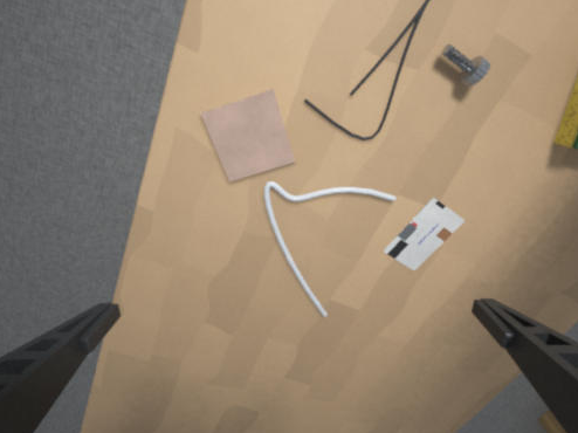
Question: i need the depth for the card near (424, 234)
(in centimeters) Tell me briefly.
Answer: Around 36.3 centimeters.

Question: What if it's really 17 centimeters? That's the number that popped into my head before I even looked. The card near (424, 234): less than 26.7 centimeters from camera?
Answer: No

